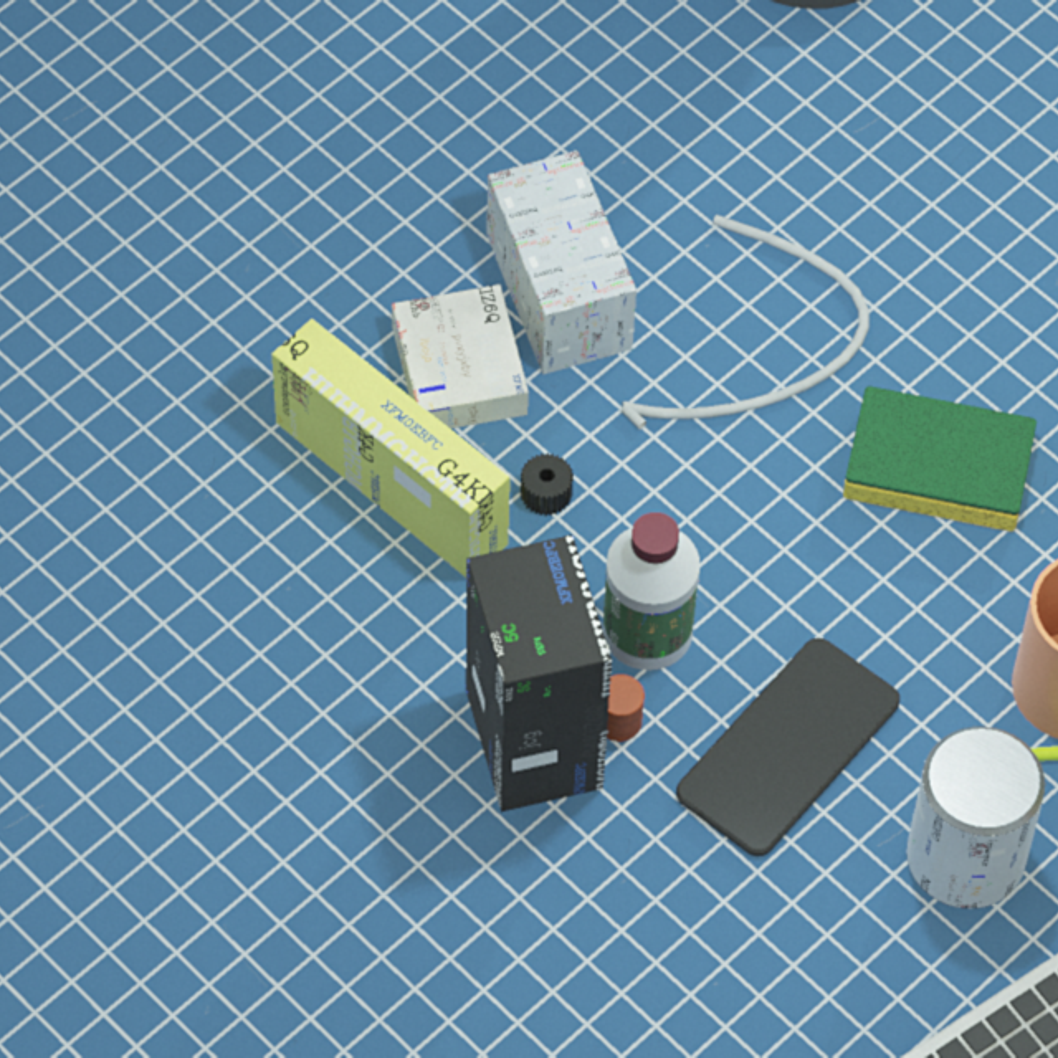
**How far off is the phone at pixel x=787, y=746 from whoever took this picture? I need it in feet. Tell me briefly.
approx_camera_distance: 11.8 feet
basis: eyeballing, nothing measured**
About 8.9 feet.

